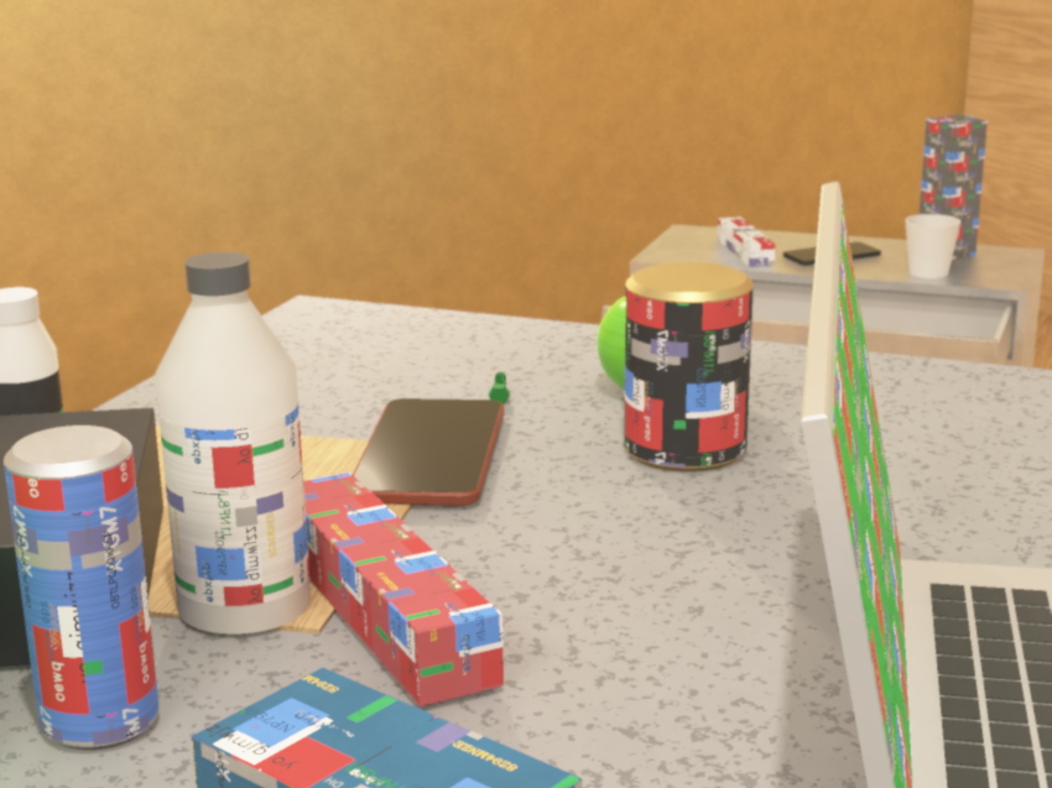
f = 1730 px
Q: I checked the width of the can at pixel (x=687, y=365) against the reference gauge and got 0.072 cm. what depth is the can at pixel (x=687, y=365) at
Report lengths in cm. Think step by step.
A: 0.072 cm can't be right, so I'll go by the picture.
Actual span ≈ 7.2 cm
Opposite edges: (626, 366), (749, 367)
Span in the image = sqrt((749 - 626)^2 + (367 - 366)^2) = 123 px
Depth = focal length * actual span / span in the image = 1730 * 7.2 / 123 = 101.3 cm
